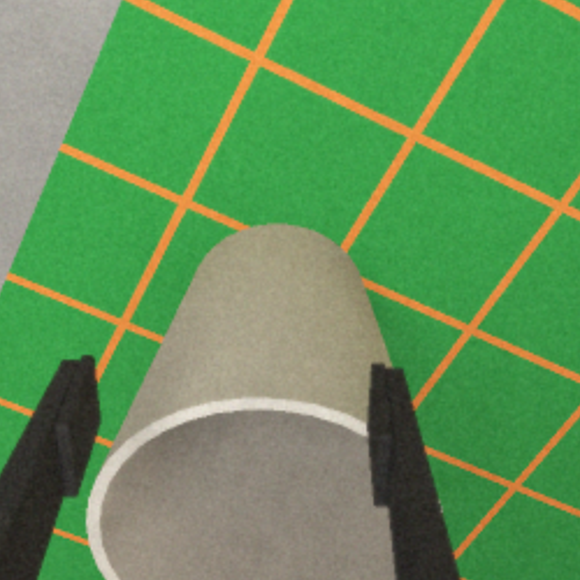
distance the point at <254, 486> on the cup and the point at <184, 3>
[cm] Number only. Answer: 13.8
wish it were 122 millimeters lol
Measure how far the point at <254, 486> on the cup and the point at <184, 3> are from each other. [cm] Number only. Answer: 13.8
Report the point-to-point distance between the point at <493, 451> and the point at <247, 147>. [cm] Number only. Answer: 14.4
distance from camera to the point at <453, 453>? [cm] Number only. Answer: 31.2
